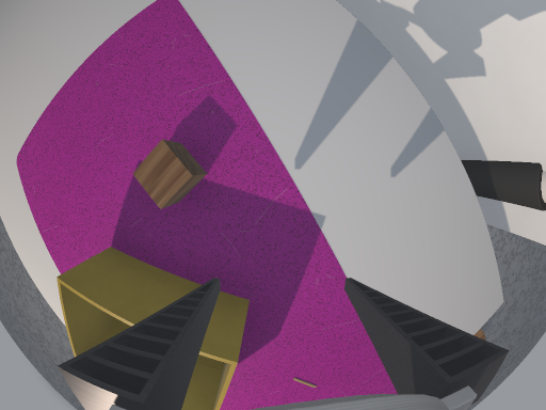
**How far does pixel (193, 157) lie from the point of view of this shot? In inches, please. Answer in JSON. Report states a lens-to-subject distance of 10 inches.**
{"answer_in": 10}

